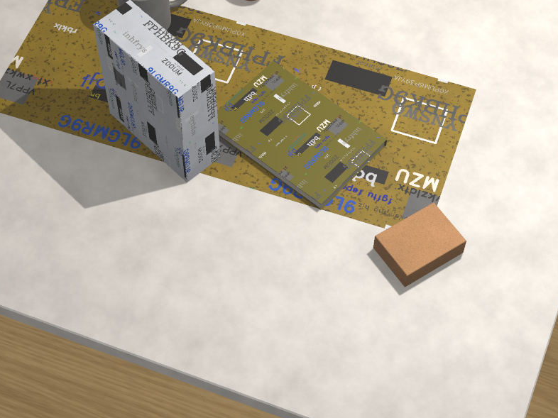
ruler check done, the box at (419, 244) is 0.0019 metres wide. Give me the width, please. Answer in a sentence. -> 0.0019 metres can't be right. It looks like about 0.11 metres.
